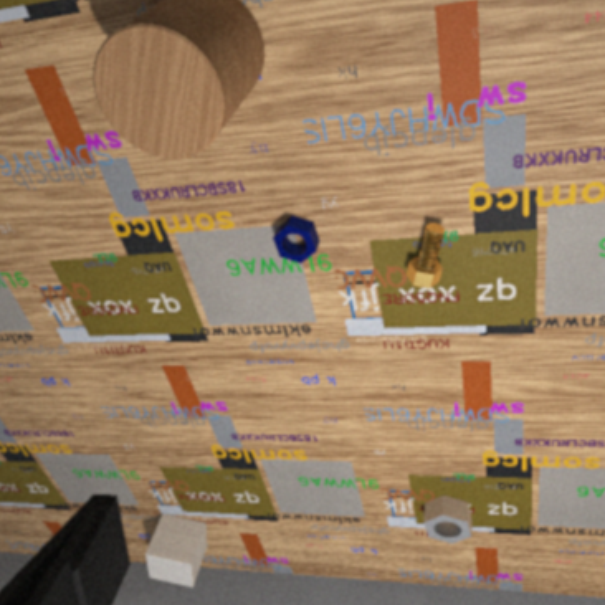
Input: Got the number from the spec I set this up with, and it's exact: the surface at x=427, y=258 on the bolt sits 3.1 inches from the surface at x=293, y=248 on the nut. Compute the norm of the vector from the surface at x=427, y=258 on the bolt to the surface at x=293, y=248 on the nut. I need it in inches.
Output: I get 3.1 inches.
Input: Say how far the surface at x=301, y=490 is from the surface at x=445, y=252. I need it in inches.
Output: I get 10.6 inches.
